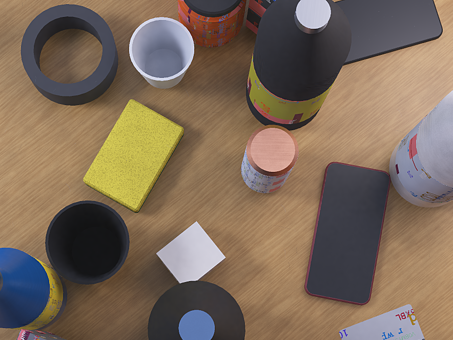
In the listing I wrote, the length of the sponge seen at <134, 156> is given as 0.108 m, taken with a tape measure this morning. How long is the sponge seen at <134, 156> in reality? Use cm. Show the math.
Real span = 10.8 cm (as stated)
Answer: 10.8 cm
